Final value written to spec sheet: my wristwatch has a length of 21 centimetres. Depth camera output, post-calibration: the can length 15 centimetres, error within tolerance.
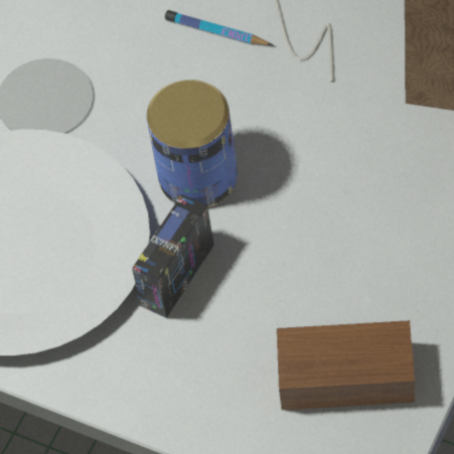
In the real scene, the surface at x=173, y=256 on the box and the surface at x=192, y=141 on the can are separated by 13 centimetres, point to point.
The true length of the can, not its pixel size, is 15 centimetres.
